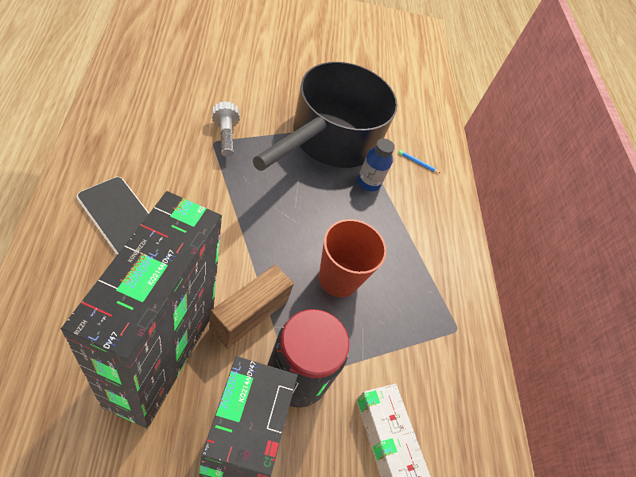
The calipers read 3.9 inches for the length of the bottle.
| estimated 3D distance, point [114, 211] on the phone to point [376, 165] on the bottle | 17 inches. |
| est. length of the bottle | 3.9 inches. |
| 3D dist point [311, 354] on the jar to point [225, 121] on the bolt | 19.1 inches. |
